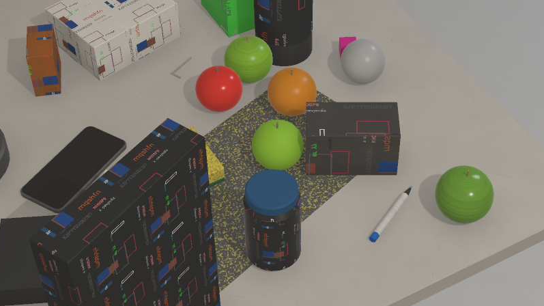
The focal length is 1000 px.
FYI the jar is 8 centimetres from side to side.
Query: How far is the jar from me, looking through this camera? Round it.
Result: 141 centimetres
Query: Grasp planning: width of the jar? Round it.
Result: 8 centimetres
